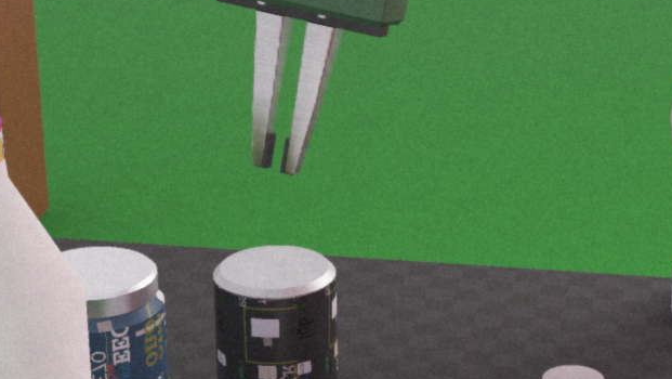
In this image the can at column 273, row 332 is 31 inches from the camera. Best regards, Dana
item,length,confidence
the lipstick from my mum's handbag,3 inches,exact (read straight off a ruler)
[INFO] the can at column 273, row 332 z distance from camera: 31 inches
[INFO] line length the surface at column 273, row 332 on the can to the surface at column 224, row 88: 89 inches
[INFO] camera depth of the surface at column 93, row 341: 29 inches
